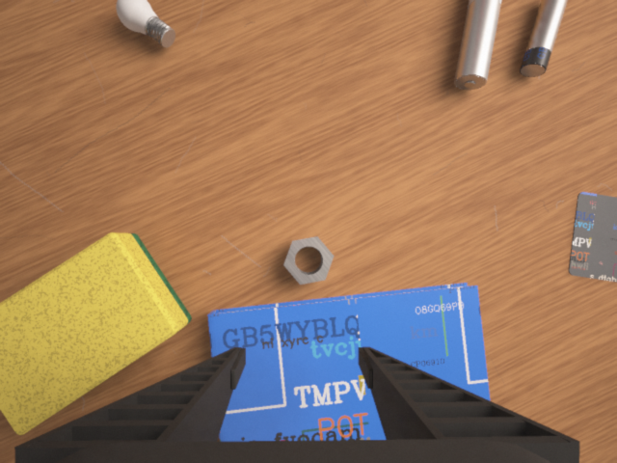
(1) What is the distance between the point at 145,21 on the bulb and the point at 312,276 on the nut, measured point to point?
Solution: 6.9 inches
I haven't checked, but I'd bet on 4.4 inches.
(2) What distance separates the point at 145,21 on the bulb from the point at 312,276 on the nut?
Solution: 6.9 inches
